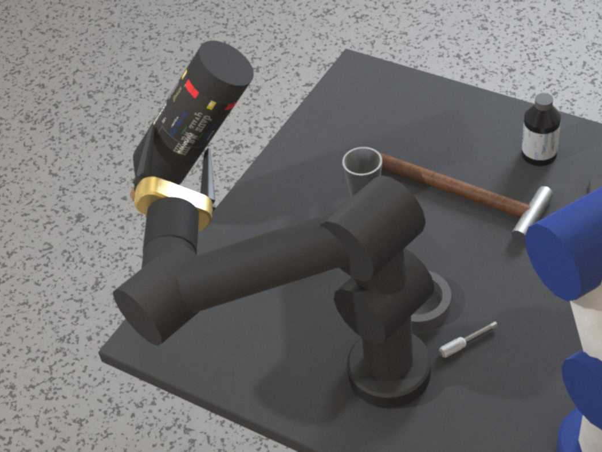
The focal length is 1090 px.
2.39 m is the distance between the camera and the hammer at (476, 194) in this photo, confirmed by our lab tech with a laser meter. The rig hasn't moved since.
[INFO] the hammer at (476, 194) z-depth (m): 2.39
